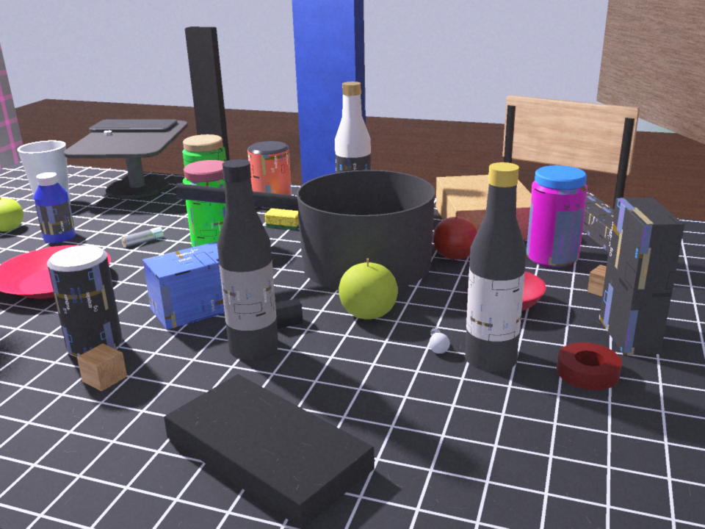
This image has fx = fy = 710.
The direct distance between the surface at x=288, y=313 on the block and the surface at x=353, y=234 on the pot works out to 14 centimeters.
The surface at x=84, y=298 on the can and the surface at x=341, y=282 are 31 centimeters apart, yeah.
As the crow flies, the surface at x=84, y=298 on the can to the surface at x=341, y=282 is 31 centimeters.
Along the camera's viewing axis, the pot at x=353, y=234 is 96 centimeters out.
